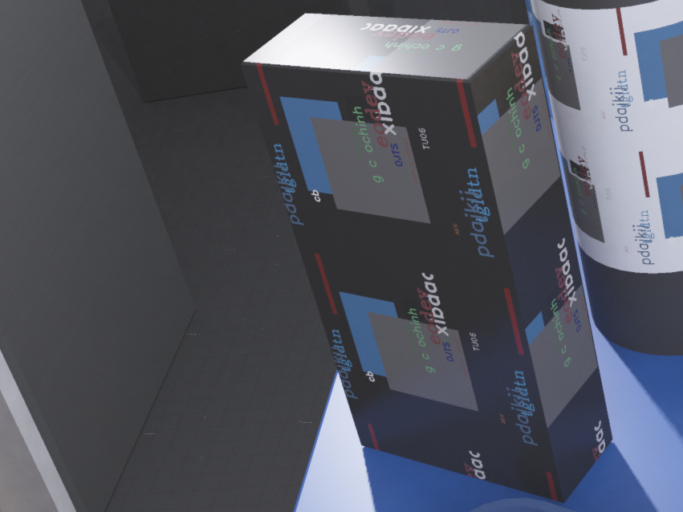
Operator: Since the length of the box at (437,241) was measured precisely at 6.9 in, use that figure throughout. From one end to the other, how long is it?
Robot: 6.9 in
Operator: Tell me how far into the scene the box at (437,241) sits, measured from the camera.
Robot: 19.1 in
